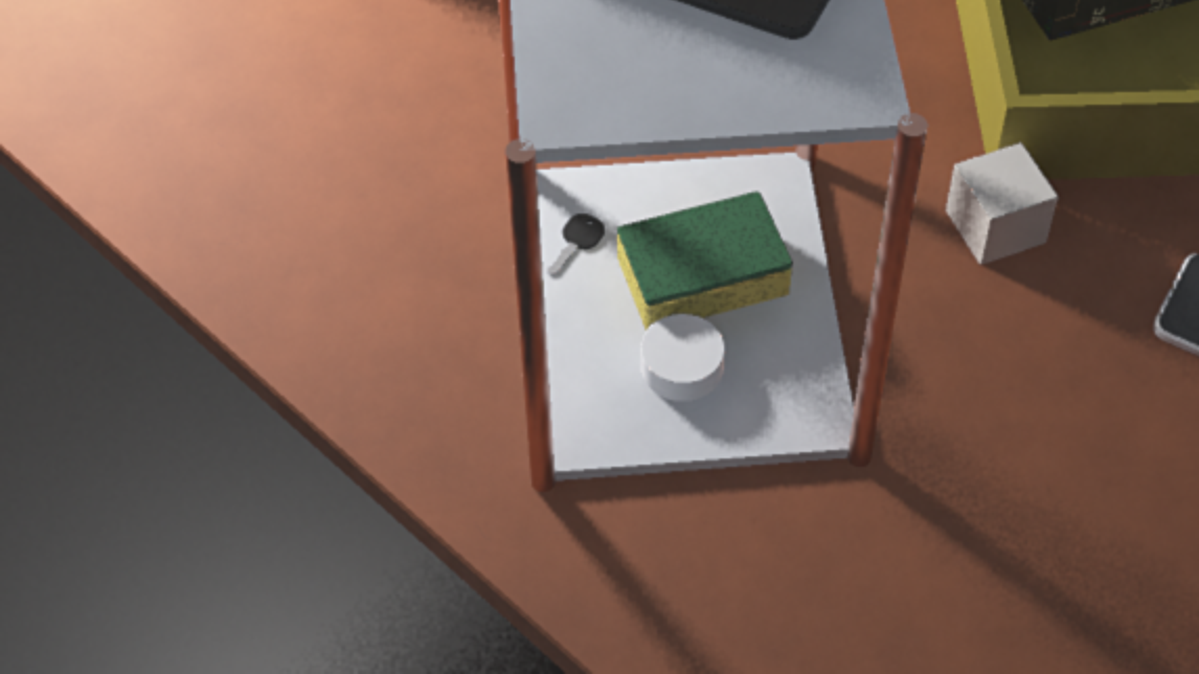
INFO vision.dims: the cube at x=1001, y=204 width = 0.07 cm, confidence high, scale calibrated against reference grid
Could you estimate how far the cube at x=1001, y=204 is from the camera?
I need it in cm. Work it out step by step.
0.07 cm can't be right, so I'll go by the picture.
Real size ≈ 6.9 cm
Opposite edges: (952, 220), (1049, 187)
Apparent size = sqrt((1049 - 952)^2 + (220 - 187)^2) = 102 px
Focal length ≈ 2030 px
Distance = focal length * real size / apparent size = 2030 * 6.9 / 102 = 137.3 cm
